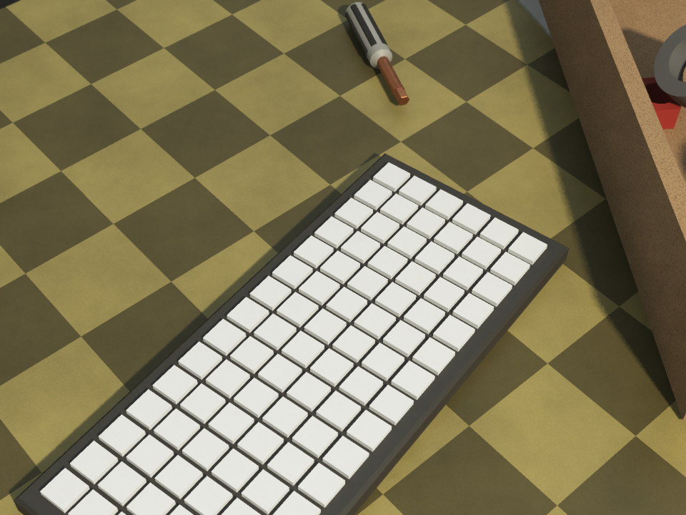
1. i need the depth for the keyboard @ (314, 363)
563 mm.
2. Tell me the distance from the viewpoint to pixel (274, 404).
Roughly 546 mm.
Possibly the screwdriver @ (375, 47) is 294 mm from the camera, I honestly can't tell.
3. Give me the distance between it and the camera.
Its depth is about 734 mm.
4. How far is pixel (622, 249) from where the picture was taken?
635 mm from the camera.
